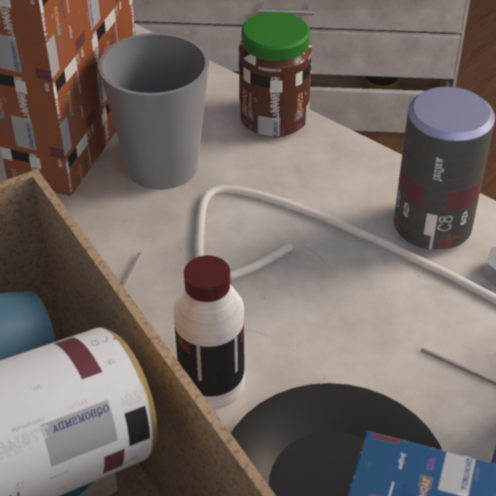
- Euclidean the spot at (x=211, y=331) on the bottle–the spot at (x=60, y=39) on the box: 28.1 cm
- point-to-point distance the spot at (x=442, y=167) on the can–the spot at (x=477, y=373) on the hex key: 15.7 cm
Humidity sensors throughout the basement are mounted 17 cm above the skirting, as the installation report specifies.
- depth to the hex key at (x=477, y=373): 75 cm
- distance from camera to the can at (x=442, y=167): 77.9 cm
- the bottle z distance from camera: 66.9 cm
